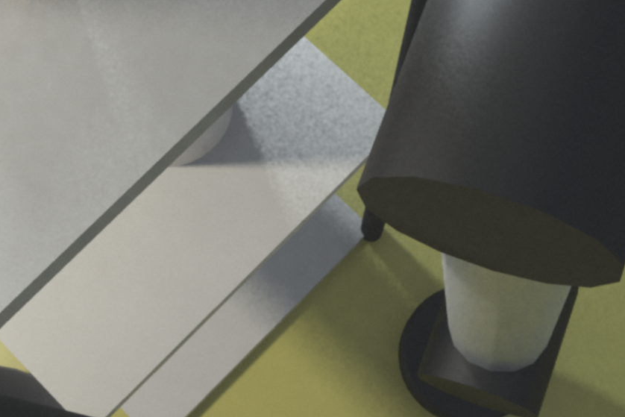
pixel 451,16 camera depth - 35 cm
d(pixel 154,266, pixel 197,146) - 8 cm
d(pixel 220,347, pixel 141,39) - 60 cm
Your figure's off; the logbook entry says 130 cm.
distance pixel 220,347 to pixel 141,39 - 130 cm
